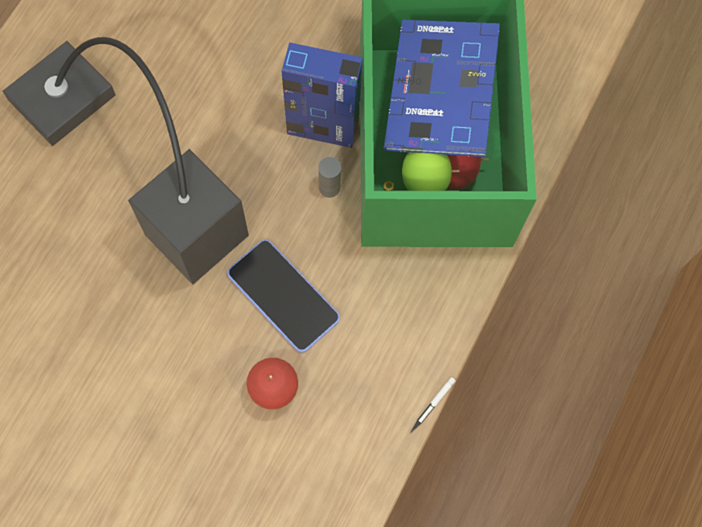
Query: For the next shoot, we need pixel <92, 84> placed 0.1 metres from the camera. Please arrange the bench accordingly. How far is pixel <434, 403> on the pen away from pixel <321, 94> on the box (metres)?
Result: about 0.4 metres
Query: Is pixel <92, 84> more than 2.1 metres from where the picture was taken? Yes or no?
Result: no
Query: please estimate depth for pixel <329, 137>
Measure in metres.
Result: about 1.4 metres
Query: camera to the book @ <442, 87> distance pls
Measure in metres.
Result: about 1.3 metres
